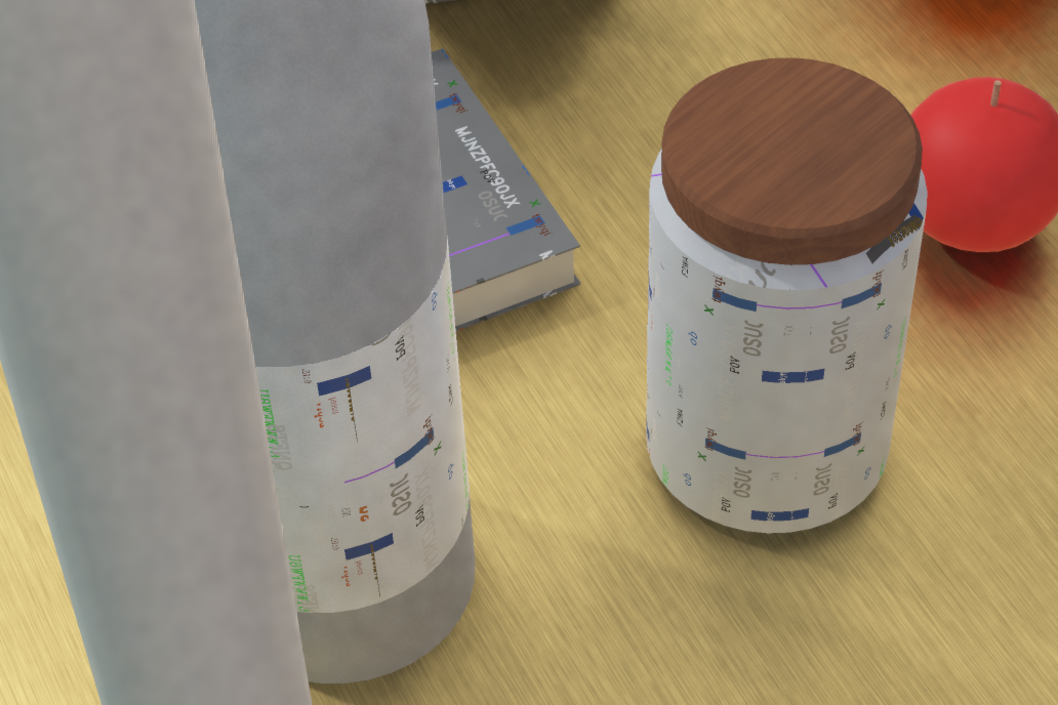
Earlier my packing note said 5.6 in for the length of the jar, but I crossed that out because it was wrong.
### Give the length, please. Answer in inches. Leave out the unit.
6.2

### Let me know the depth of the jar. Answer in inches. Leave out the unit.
25.3

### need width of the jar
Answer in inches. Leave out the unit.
3.2

